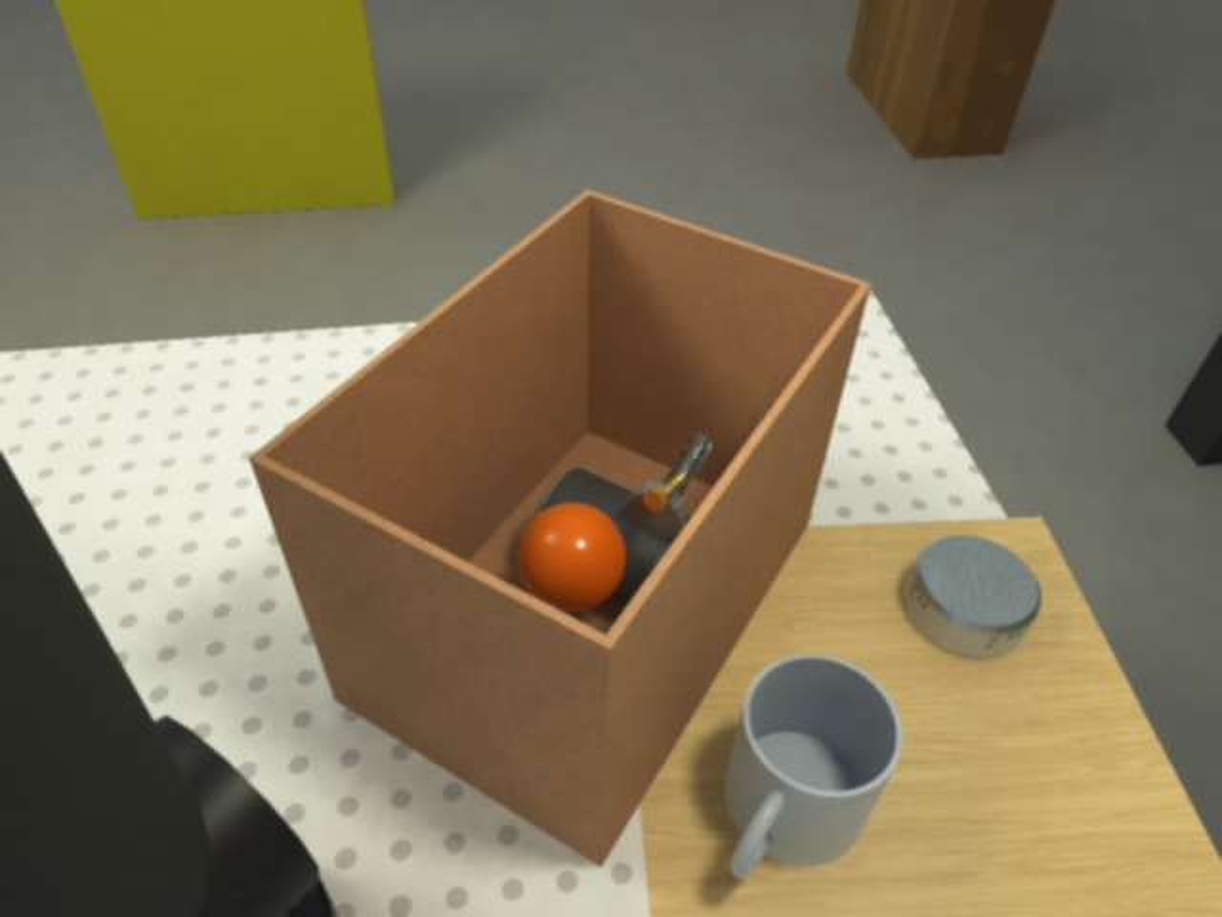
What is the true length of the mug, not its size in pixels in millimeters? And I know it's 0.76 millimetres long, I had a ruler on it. It looks closer to 116 millimetres, so I'd double-check that 0.76 millimetres.
